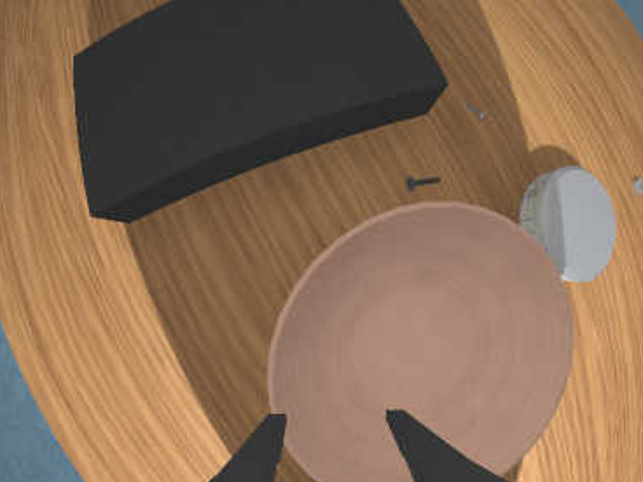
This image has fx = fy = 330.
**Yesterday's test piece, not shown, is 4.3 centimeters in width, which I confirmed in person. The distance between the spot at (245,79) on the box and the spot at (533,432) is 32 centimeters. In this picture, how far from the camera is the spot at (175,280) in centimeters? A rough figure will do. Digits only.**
25

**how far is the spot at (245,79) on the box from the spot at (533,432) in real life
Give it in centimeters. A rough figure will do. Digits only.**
32

